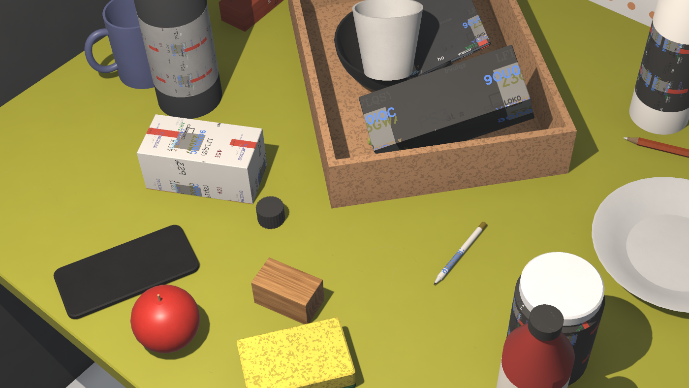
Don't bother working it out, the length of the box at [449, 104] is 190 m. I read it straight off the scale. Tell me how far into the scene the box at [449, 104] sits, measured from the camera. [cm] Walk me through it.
190 m can't be right, so I'll go by the picture.
Physical size ≈ 19.4 cm
Edges: (368, 132), (524, 80)
Apparent size = √((524 − 368)² + (132 − 80)²) = 164 px
Focal length ≈ 980 px
Depth = focal length × physical size / apparent size = 980 × 19.4 / 164 = 115.9 cm
